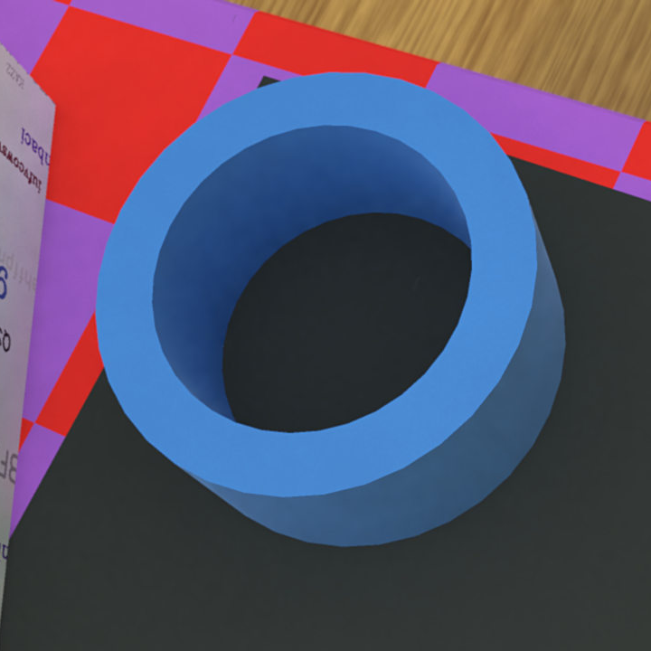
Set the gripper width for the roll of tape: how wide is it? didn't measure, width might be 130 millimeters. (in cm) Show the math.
Distance: about 34.5 cm
Endpoints: (156, 159), (527, 450)
Size in the image = sqrt((527 - 156)^2 + (450 - 159)^2) = 472 px
Focal length: about 1440 px
Actual size = distance * size in the image / focal length = 34.5 * 472 / 1440 = 11.3 cm
